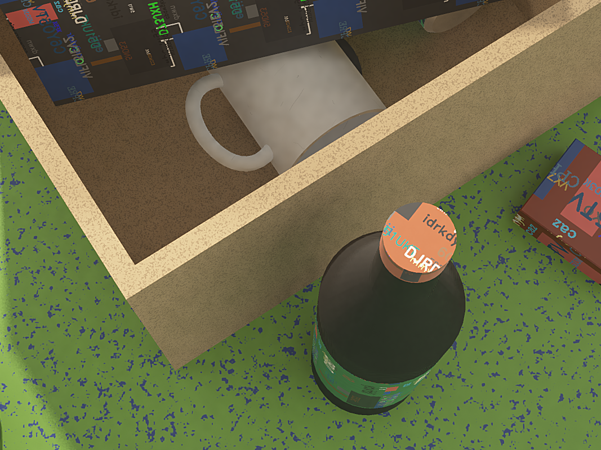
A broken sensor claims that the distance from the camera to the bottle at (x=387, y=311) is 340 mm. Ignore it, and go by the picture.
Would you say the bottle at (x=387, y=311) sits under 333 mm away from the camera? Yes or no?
no
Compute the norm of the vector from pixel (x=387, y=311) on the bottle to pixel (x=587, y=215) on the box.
286 mm
